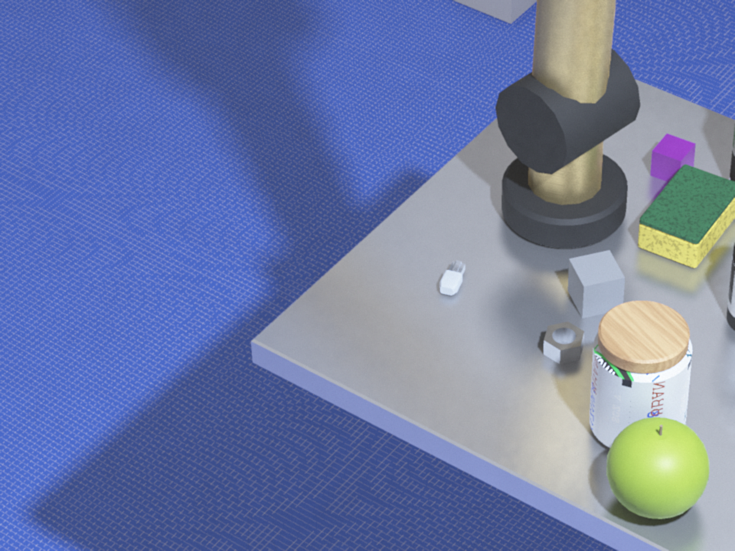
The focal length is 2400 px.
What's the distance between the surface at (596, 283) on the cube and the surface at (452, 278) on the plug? 0.13 metres
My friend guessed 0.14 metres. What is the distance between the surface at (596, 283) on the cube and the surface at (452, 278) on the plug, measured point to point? 0.13 metres
